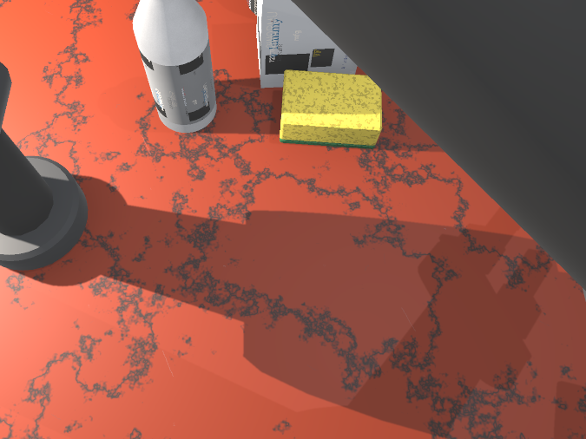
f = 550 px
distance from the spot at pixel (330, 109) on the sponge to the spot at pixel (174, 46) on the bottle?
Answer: ~15.6 cm.
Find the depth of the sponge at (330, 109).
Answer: ~50.1 cm.
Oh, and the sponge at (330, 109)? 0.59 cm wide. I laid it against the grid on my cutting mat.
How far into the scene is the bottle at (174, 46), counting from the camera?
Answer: ~41.6 cm.
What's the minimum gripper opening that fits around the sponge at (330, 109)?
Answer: About 9.1 cm, going by the photo. Is 0.59 cm a typo?
